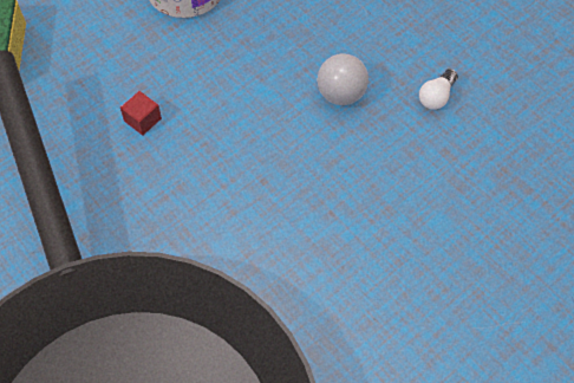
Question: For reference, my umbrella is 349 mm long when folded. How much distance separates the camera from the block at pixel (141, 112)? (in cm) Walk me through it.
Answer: Real span ≈ 2.7 cm
Edge pixels: (128, 100), (154, 125)
Span in the image = sqrt((154 - 128)^2 + (125 - 100)^2) = 36 px
Focal length ≈ 760 px
Depth = focal length * real span / span in the image = 760 * 2.7 / 36 = 57.0 cm
